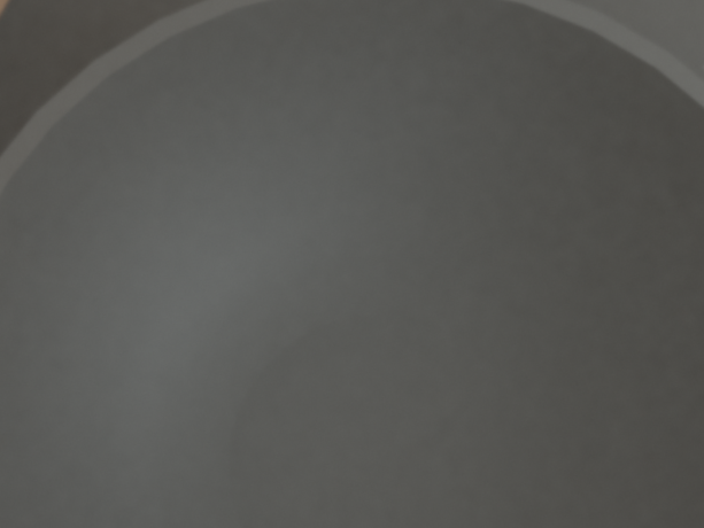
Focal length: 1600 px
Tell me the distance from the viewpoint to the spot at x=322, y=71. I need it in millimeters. 236 mm
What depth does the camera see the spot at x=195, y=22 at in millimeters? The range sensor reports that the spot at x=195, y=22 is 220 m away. 220 m can't be right. It looks like about 219 mm.
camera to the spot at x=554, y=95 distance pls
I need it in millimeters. 233 mm
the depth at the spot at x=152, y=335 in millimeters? 242 mm
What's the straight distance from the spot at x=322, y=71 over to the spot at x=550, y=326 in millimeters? 53 mm
